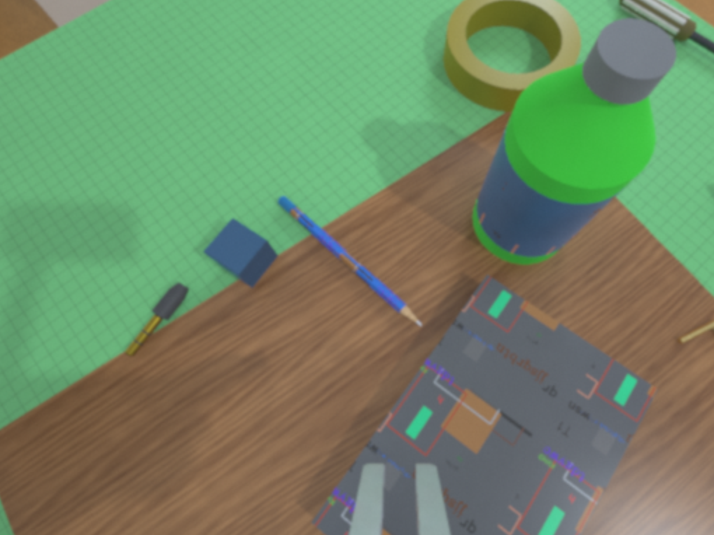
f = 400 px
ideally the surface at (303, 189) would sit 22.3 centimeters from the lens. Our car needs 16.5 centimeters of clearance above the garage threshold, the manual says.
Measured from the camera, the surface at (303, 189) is 30.9 centimeters away.
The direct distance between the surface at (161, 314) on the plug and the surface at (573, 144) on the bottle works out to 25.8 centimeters.
